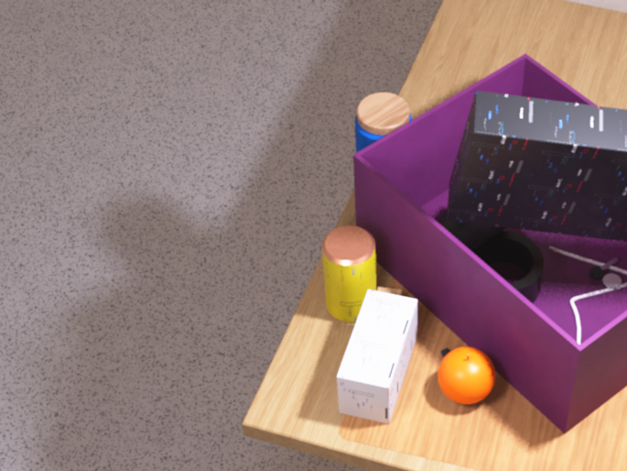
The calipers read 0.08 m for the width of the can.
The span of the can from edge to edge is 0.08 m.
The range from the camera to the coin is 2.11 m.
